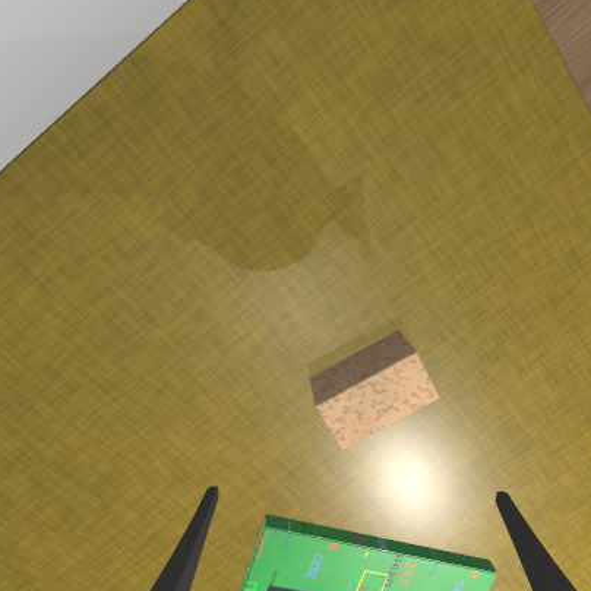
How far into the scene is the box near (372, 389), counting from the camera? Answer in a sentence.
It's roughly 32.5 centimetres from the lens.

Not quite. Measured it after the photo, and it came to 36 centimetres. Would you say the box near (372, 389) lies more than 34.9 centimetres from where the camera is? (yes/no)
yes

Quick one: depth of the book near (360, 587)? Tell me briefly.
44.7 centimetres from the camera.

